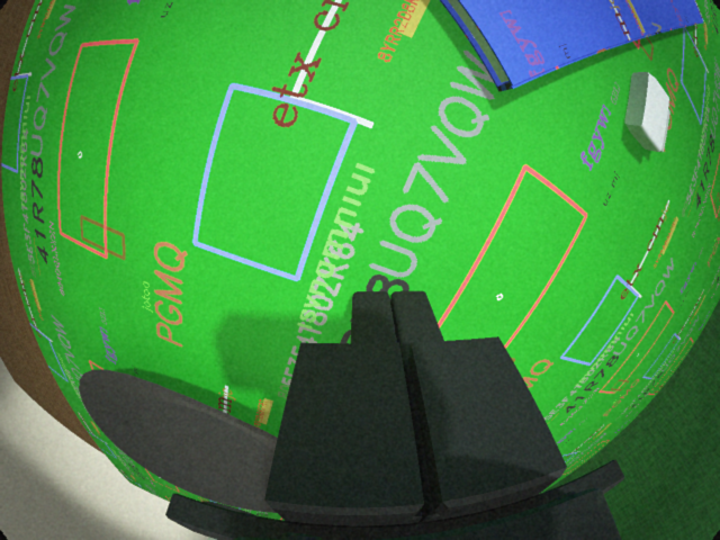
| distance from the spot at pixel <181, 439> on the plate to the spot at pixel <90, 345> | 0.093 m |
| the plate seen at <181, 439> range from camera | 0.146 m |
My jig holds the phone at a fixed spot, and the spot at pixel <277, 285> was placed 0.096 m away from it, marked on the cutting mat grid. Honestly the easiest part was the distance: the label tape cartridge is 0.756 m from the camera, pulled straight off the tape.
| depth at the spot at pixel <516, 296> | 0.102 m |
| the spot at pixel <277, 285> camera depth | 0.096 m |
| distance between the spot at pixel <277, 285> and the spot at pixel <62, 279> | 0.139 m |
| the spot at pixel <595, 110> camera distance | 0.067 m |
